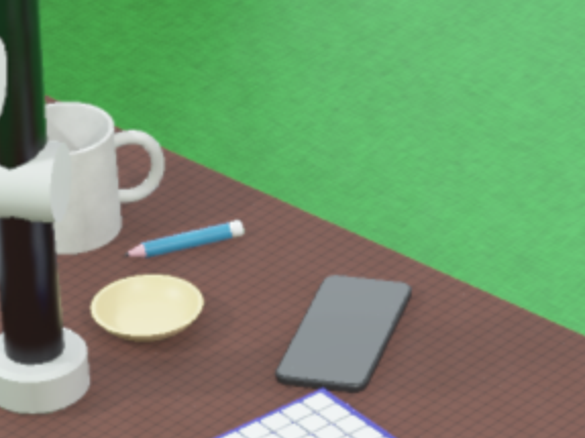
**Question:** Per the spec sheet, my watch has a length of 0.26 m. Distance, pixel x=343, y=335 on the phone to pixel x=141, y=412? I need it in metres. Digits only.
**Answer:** 0.17

